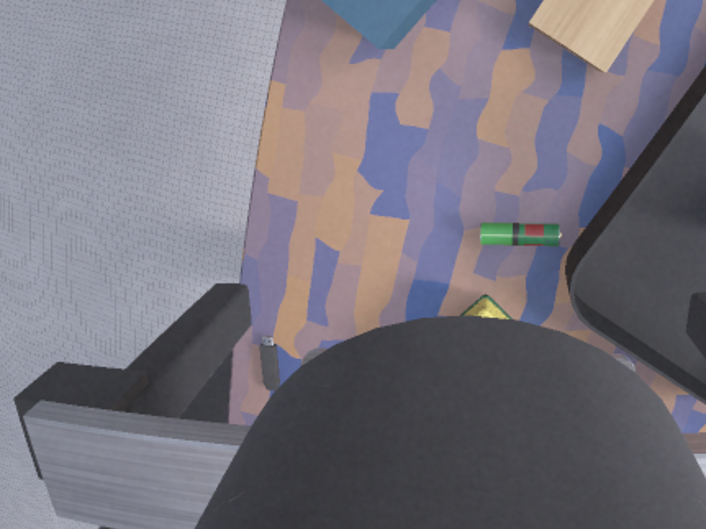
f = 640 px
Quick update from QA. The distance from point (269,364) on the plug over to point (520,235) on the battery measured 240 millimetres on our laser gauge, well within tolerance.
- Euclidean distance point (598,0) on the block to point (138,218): 1247 millimetres
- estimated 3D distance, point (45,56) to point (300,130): 1188 millimetres
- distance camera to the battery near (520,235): 446 millimetres
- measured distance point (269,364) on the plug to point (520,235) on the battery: 240 millimetres
